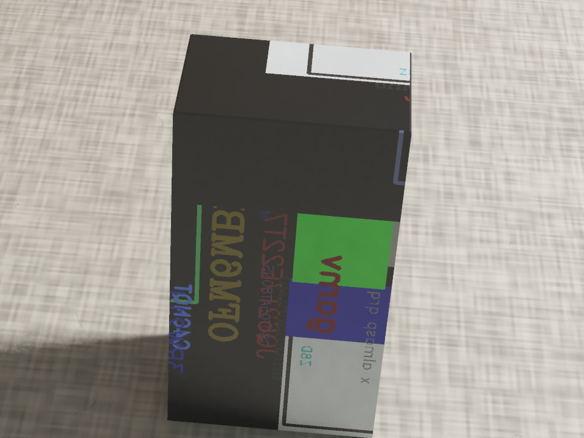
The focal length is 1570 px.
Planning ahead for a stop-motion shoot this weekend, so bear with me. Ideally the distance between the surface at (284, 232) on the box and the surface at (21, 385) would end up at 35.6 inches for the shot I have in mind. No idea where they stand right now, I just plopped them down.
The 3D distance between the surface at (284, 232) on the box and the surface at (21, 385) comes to 6.3 inches.
